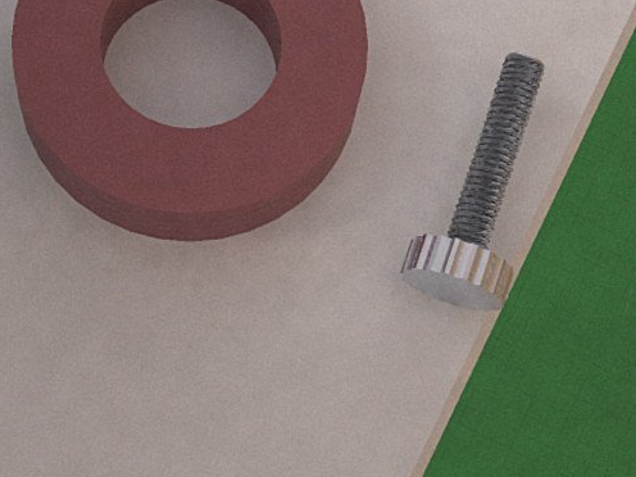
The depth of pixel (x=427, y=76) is 43.7 cm.
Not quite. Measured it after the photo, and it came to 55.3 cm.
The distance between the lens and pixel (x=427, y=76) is 55.3 cm.
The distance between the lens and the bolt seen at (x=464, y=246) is 51.8 cm.
